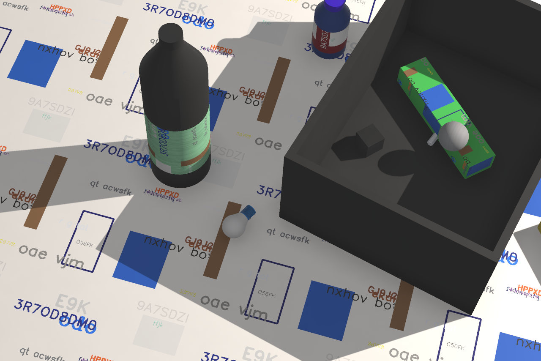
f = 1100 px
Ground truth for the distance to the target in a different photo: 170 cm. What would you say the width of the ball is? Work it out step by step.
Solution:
Distance from the camera ≈ 155.0 cm
Edge pixels: (438, 136), (468, 136)
Span in the image = 468 - 438 = 30 px
Real span = distance from the camera · span in the image / focal length = 155.0 · 30 / 1100 = 4.2 cm
